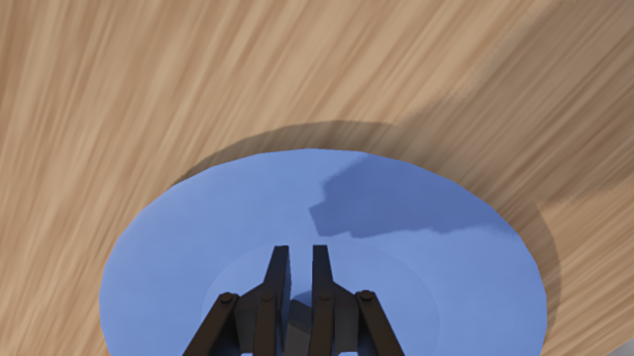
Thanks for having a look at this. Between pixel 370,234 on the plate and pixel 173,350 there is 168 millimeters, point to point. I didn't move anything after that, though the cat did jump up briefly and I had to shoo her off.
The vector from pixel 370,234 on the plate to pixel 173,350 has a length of 168 millimeters.
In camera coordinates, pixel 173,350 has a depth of 245 millimeters.
